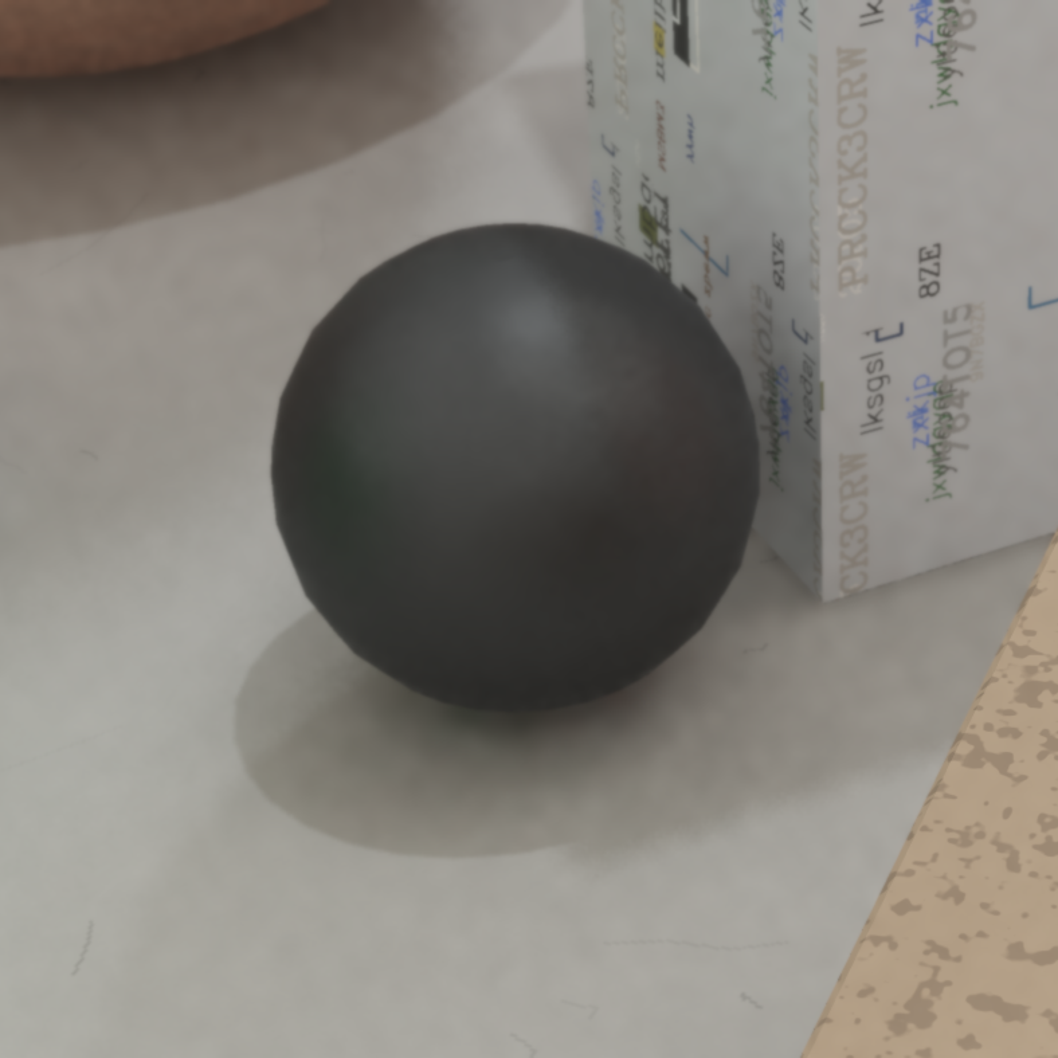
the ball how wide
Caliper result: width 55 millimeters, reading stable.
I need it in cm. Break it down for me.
Actual span = 5.5 cm (your figure)
So the width is 5.5 cm.
